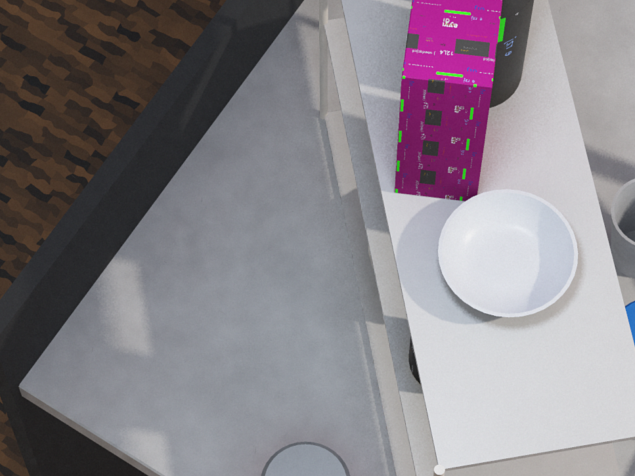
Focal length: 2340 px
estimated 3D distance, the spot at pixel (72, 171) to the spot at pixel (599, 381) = 1.39 m
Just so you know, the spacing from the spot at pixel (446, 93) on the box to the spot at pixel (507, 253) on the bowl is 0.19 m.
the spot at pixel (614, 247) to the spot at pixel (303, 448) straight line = 0.35 m
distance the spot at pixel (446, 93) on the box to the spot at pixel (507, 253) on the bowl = 0.19 m
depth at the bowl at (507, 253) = 1.83 m
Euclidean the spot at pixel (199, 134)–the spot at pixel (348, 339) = 0.25 m
